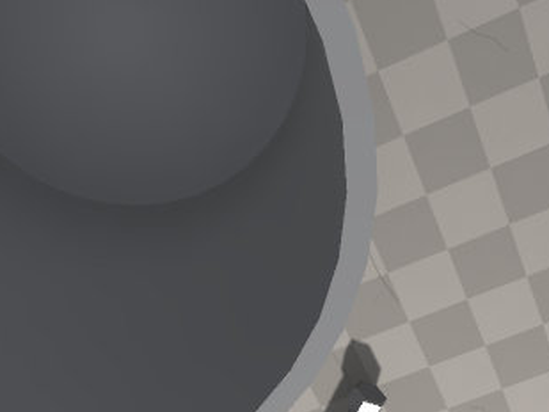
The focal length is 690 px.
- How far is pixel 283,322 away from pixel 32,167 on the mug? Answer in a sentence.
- The straight-line distance between pixel 32,167 on the mug and pixel 283,322 is 10.5 cm.
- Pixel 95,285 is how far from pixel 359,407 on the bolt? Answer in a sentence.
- The segment joining pixel 359,407 on the bolt and pixel 95,285 has a length of 9.1 cm.
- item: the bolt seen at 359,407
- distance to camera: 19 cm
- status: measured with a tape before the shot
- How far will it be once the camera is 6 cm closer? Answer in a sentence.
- It works out to 13 cm.
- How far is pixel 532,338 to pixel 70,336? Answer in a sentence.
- Going straight from pixel 532,338 to pixel 70,336 covers 13.2 cm.
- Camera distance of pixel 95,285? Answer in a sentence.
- Seen from the camera, pixel 95,285 lies at a depth of 13.5 cm.
